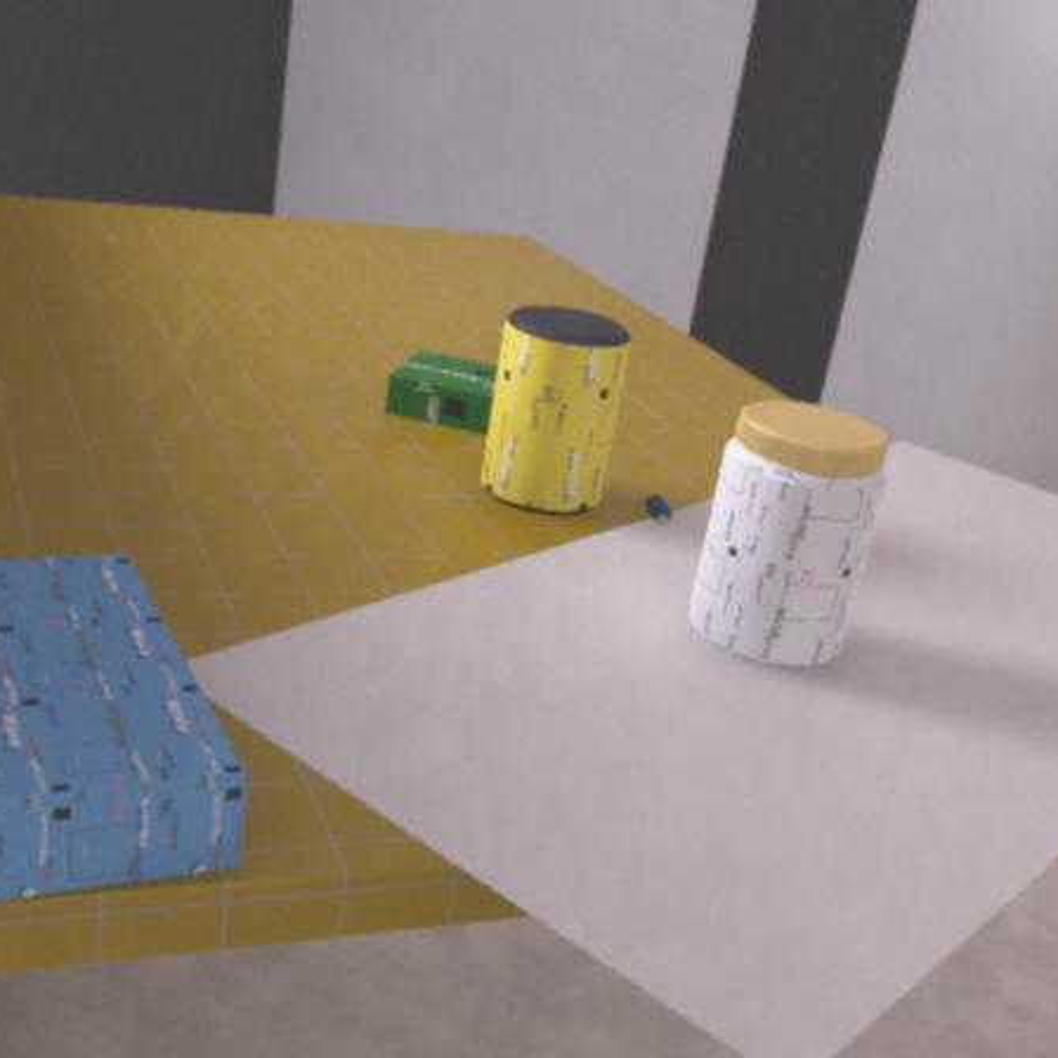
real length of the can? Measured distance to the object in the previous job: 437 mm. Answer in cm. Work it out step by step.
Depth ≈ 86.9 cm
Endpoints: (537, 513), (571, 311)
Size in pixels = √((571 - 537)² + (513 - 311)²) = 205 px
Focal length ≈ 1480 px
Actual size = depth · size in pixels / focal length = 86.9 · 205 / 1480 = 12.0 cm
